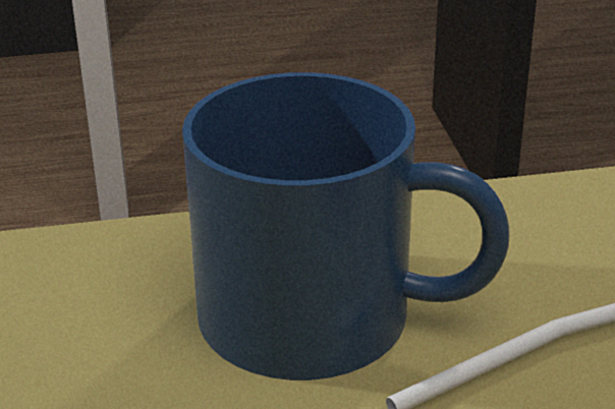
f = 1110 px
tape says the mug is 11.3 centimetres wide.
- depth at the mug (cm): 38
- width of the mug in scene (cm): 11.3
